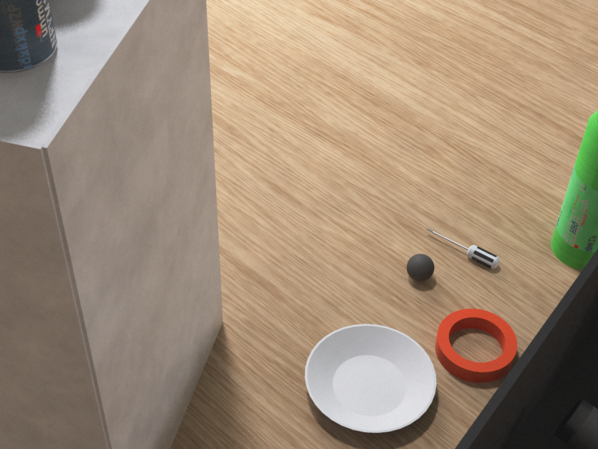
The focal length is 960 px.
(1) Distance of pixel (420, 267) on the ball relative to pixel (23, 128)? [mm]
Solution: My estimate is 776 millimeters.
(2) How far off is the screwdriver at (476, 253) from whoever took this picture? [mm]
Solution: Estimated at 1401 millimeters.
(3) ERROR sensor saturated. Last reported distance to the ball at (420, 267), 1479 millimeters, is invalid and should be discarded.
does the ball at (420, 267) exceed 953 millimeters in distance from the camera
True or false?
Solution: True.
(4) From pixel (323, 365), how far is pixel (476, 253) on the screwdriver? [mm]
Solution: Around 302 millimeters.
